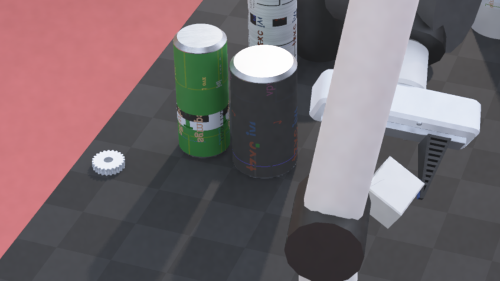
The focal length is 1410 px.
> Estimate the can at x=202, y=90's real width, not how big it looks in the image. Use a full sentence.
The can at x=202, y=90 has a width of 0.05 metres.
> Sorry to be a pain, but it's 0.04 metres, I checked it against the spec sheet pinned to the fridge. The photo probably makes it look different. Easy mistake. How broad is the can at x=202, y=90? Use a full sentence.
The width across the can at x=202, y=90 works out to 0.04 metres.
